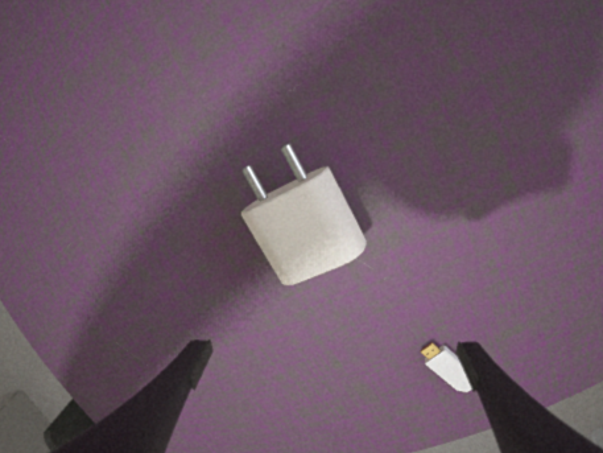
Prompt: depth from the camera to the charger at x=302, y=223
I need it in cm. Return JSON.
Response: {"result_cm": 14.3}

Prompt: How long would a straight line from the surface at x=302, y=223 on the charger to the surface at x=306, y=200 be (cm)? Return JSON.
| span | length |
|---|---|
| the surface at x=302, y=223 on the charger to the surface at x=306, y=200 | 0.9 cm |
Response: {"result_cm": 0.9}

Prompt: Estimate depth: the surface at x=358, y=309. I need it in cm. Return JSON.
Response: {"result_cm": 16.6}

